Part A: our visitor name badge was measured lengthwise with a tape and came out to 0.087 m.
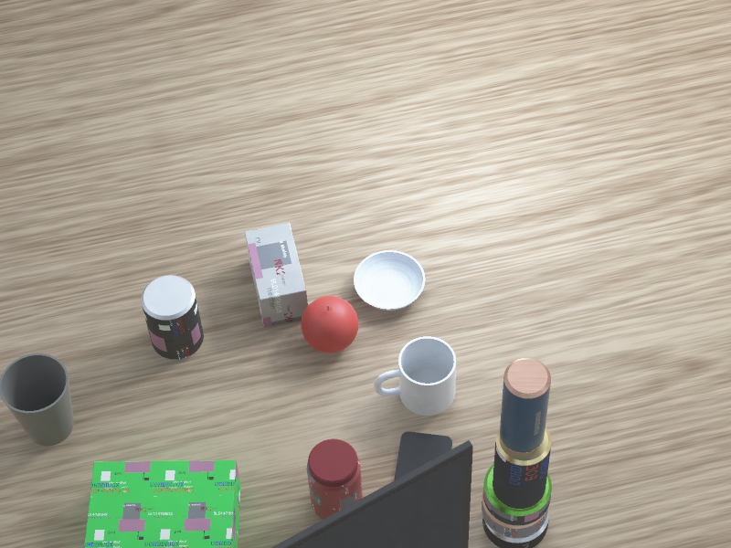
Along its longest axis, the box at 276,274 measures 0.14 m.
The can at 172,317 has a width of 0.07 m.
